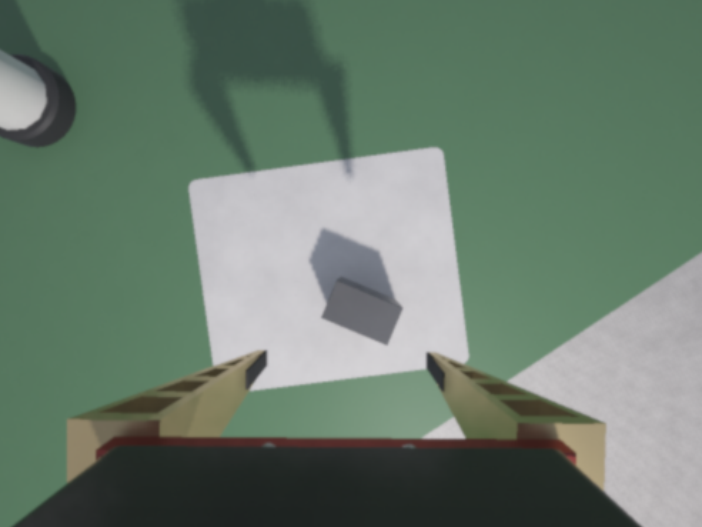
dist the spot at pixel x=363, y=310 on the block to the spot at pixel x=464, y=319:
12.7 centimeters
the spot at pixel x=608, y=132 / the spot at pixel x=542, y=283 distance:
17.9 centimeters
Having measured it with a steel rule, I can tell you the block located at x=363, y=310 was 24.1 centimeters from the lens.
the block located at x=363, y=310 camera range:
24.1 centimeters
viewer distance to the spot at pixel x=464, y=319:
29.2 centimeters
